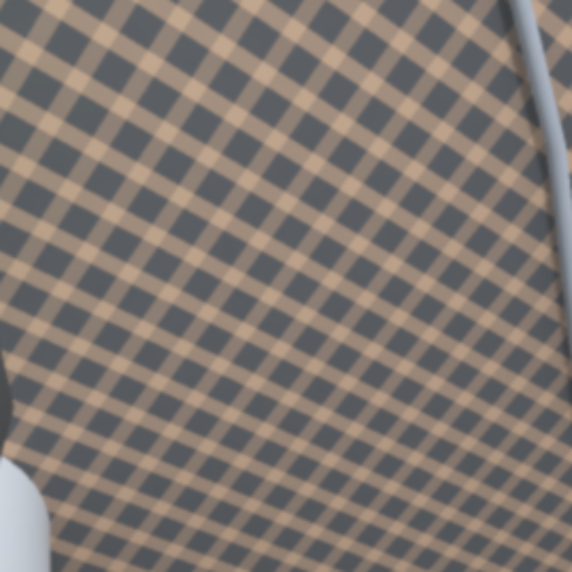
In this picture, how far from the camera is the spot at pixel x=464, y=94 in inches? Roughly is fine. Approx. 9 inches
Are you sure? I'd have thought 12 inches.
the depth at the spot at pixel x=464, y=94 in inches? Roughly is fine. Approx. 9 inches
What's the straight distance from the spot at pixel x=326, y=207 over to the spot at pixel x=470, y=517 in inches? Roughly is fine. Approx. 5 inches
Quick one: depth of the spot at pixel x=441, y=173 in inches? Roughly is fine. Approx. 9 inches
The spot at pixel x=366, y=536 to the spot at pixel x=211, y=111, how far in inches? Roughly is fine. Approx. 6 inches
